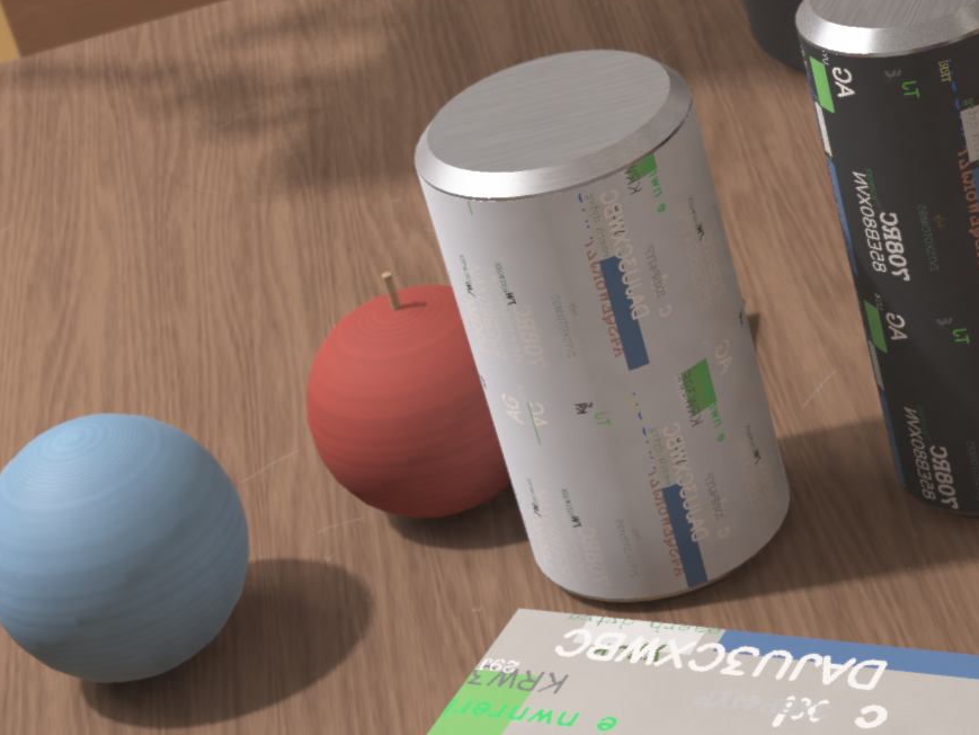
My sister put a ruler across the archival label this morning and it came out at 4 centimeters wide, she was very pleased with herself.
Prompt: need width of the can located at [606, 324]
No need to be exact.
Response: 6 centimeters

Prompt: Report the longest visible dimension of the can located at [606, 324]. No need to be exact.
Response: 13 centimeters

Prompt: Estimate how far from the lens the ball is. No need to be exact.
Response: 70 centimeters

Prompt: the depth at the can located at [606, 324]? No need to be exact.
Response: 67 centimeters

